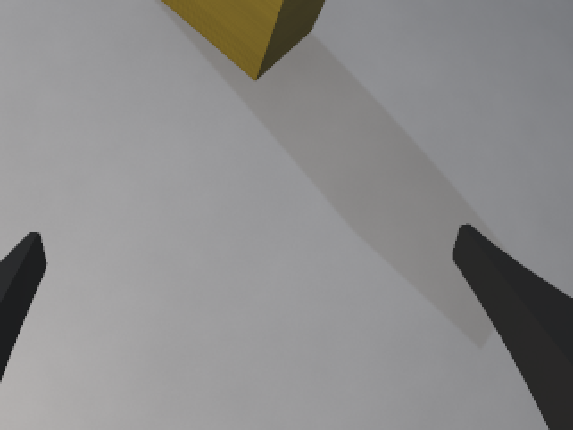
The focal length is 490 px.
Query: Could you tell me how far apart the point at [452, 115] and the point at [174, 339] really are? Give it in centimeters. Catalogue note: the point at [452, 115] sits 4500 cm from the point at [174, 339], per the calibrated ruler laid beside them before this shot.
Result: I think there's been a mix-up: it looks like 15.5 cm, not 4500 cm.
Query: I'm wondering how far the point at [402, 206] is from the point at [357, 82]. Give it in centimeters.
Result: About 5.7 cm, straight-line.
